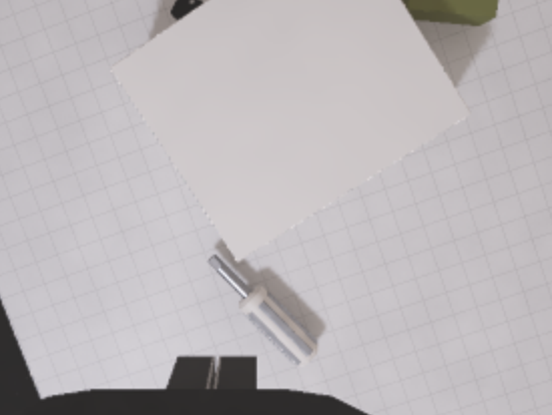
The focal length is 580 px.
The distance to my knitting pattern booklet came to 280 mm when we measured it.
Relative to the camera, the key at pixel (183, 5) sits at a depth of 445 mm.
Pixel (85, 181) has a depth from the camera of 465 mm.
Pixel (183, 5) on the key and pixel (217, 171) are 152 mm apart.
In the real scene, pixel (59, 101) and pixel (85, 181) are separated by 69 mm, point to point.
